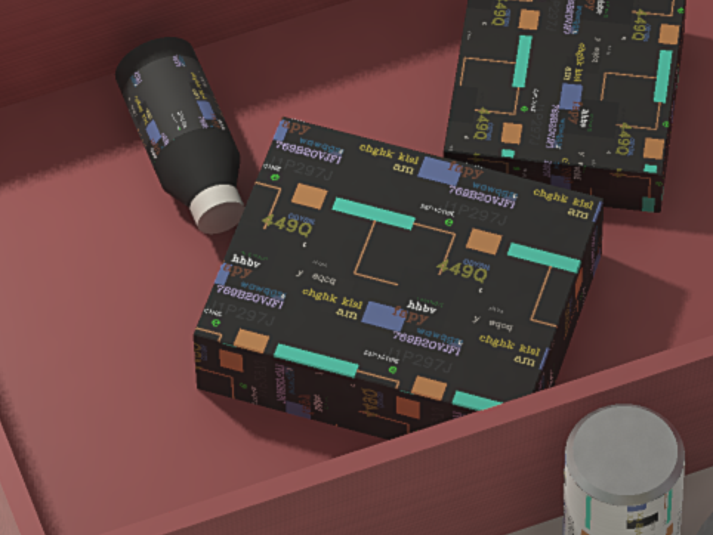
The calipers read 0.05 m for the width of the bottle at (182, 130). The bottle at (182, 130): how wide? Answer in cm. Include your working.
Physical size ≈ 5.0 cm (as stated)
No estimate is needed, so the answer is 5.0 cm.
